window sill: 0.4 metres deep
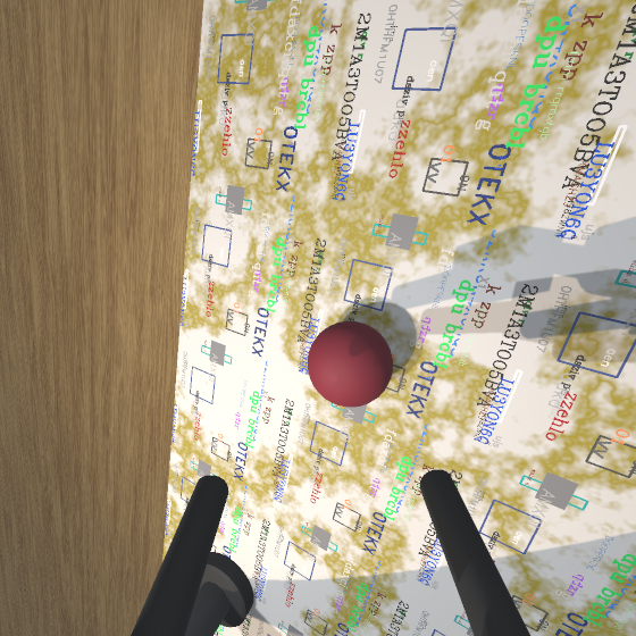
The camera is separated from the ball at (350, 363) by 0.21 metres.
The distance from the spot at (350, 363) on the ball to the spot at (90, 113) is 1.68 metres.
